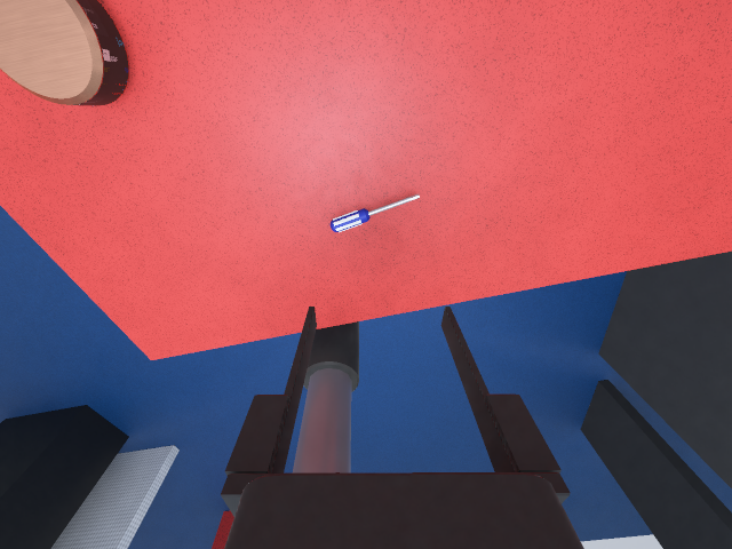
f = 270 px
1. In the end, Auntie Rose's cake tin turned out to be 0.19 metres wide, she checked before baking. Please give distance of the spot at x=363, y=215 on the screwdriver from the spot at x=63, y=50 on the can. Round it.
0.25 metres
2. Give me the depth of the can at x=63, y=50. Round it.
0.19 metres
